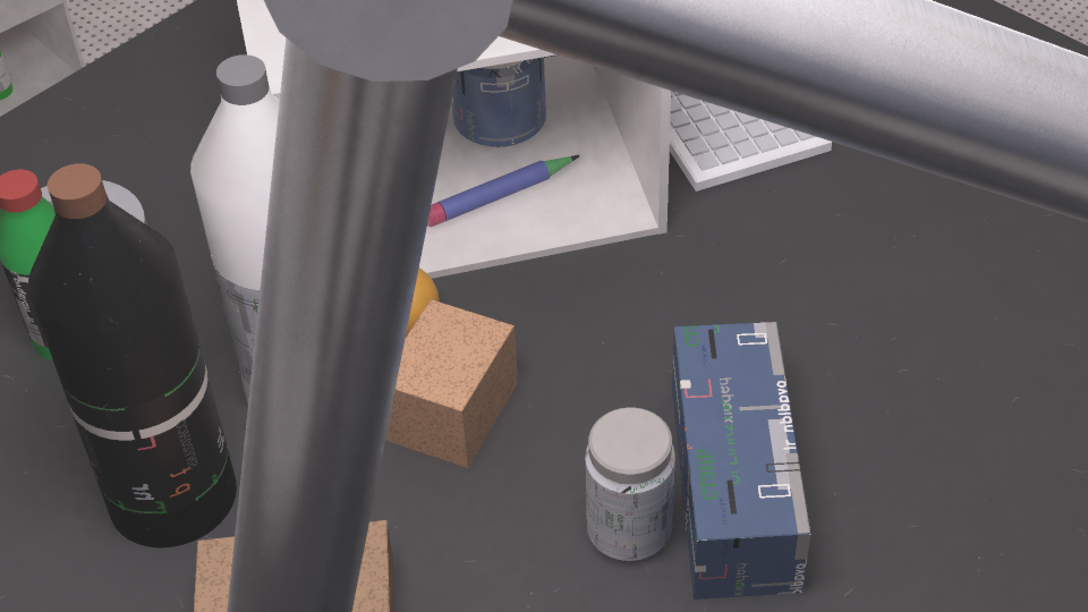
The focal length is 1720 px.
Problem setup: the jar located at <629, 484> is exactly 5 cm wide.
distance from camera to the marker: 122.1 cm
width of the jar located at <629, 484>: 5 cm
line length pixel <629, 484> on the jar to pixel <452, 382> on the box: 14.1 cm
